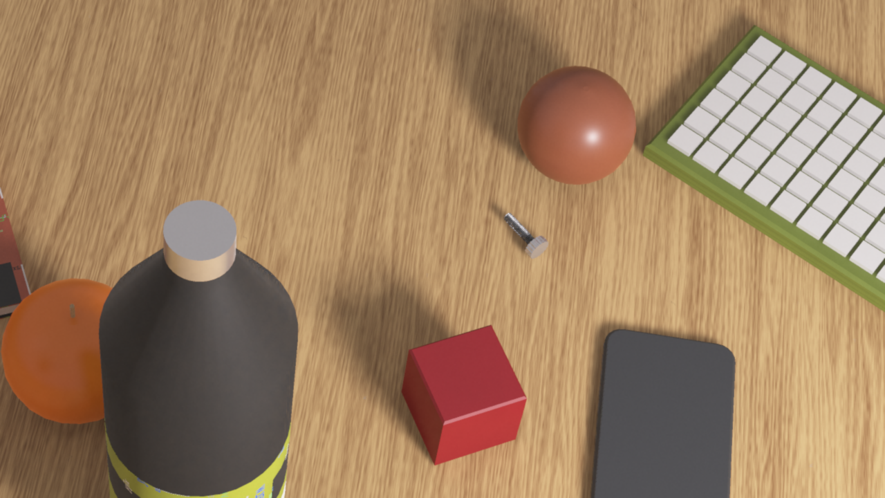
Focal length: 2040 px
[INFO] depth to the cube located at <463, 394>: 111 cm
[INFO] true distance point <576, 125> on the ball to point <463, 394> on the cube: 19 cm
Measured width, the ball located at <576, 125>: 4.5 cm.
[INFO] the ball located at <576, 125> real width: 4.5 cm
